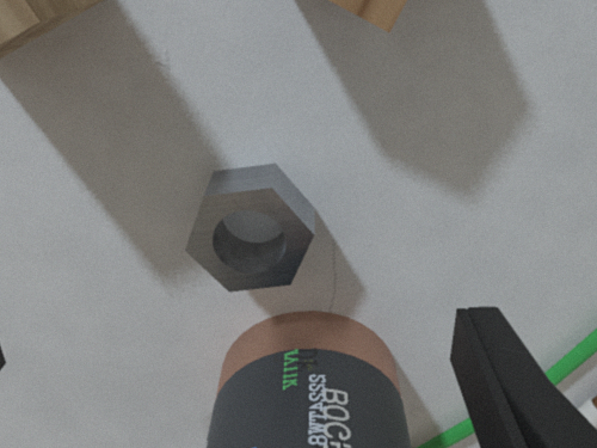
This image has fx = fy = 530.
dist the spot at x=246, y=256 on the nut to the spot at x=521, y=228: 6.9 centimetres
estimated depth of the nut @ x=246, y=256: 12.9 centimetres
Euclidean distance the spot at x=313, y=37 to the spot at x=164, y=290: 7.6 centimetres
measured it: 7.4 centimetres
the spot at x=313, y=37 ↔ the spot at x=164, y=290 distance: 7.4 centimetres
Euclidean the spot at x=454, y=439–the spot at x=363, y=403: 5.9 centimetres
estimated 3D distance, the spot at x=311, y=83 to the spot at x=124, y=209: 5.3 centimetres
